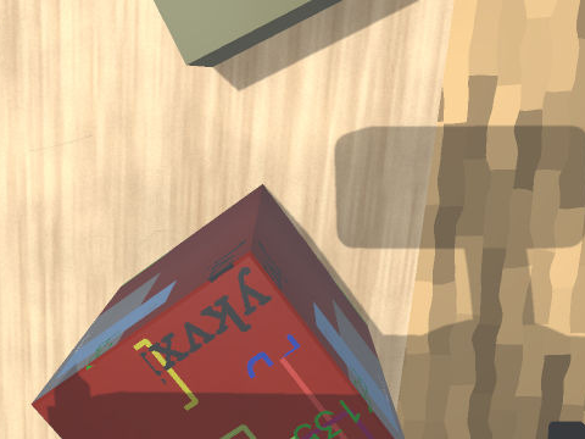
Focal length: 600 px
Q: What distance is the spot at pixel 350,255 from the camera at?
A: 235mm
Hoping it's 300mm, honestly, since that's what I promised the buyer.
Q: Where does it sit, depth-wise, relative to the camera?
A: 235mm
